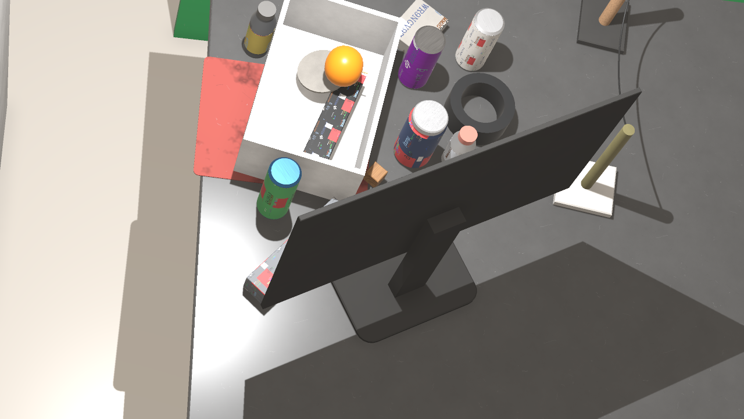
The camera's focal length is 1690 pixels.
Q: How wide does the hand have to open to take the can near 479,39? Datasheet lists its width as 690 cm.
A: It looks closer to 5 cm, so I'd double-check that 690 cm.
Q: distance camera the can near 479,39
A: 284 cm
